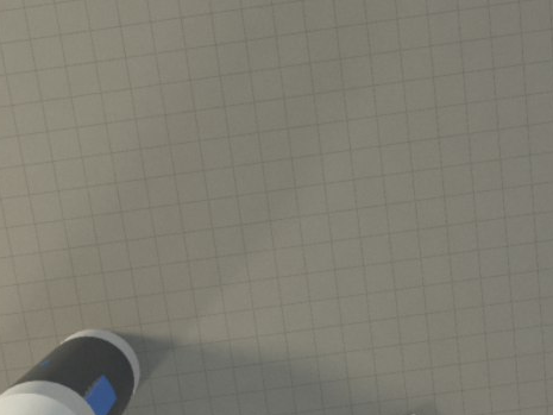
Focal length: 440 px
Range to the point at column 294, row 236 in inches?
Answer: 12.8 inches
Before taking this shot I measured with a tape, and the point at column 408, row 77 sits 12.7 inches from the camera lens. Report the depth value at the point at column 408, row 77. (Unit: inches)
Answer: 12.7 inches
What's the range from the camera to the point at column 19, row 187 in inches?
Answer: 12.3 inches
